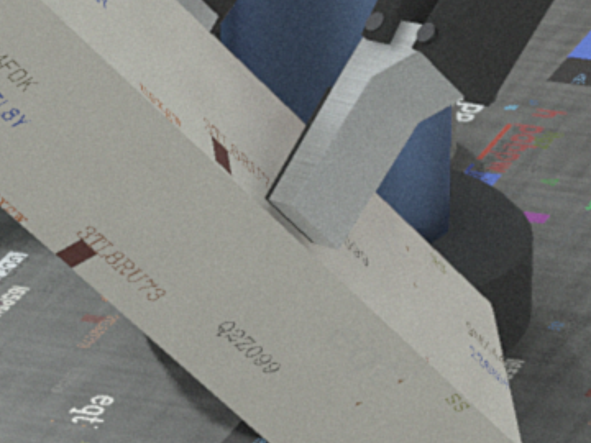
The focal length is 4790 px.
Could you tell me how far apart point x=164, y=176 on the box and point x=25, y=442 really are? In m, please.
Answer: I'd say 0.452 meters.
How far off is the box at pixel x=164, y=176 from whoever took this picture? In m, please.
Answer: It's 0.984 meters away.
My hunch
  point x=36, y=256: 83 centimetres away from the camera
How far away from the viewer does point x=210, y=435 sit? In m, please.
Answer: Around 1.432 meters.
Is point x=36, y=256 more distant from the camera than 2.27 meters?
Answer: No.
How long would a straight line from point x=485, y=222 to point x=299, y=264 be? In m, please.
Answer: Roughly 0.49 meters.
